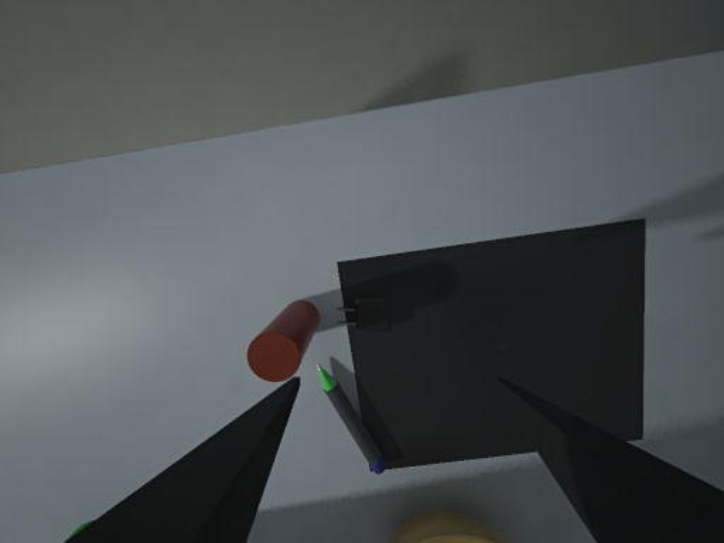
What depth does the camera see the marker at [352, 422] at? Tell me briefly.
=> It's roughly 10 inches from the lens.
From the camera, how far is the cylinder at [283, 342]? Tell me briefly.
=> Estimated at 6.9 inches.
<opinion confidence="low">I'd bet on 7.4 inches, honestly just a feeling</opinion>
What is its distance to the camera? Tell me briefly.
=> Roughly 6.9 inches.
